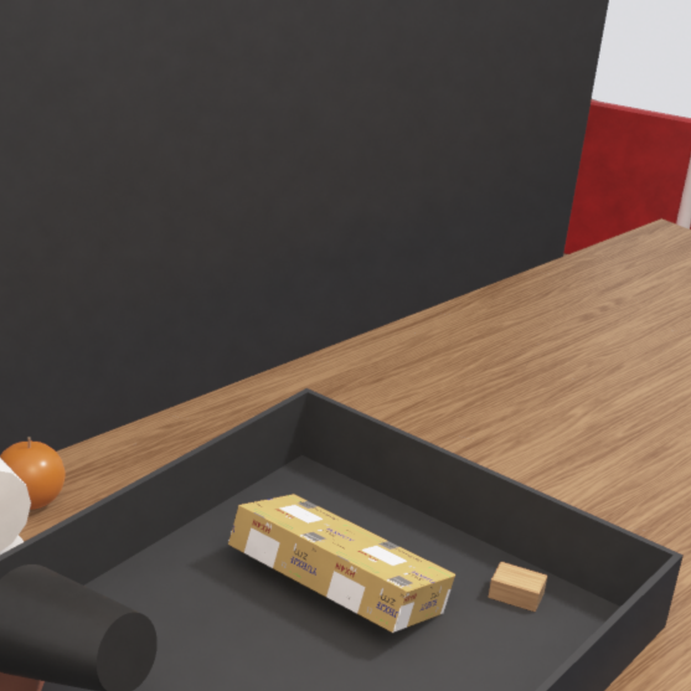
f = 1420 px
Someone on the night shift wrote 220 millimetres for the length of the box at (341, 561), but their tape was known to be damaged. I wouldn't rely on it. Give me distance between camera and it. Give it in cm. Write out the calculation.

Real size ≈ 19.3 cm
Opposite edges: (237, 510), (441, 612)
Apparent size = √((441 − 237)² + (612 − 510)²) = 228 px
Distance from the camera = focal length × real size ÷ apparent size = 1420 × 19.3 ÷ 228 = 120.2 cm
